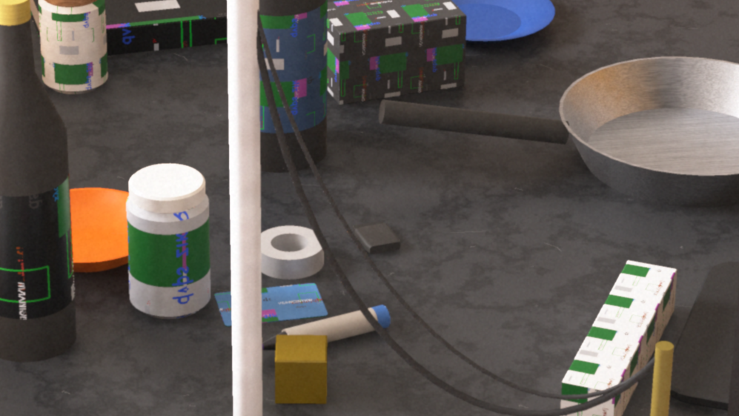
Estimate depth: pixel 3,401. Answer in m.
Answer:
2.1 m
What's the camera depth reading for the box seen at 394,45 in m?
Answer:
2.5 m
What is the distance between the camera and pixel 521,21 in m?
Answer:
2.7 m
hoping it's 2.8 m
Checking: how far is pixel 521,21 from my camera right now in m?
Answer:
2.7 m
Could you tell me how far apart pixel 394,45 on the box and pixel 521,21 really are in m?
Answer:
0.2 m
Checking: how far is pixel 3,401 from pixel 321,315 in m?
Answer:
0.3 m
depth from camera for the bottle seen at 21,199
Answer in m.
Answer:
2.1 m
